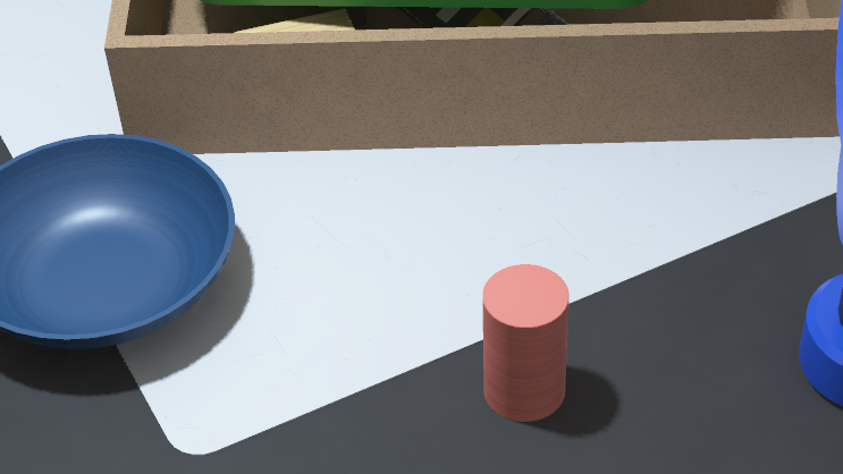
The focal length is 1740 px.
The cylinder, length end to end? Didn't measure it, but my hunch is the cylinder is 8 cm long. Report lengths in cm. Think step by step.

Depth ~ 81.9 cm
Edges: (525, 264), (525, 421)
Apparent size = 421 - 264 = 157 px
True size = depth * apparent size / focal length = 81.9 * 157 / 1740 = 7.4 cm
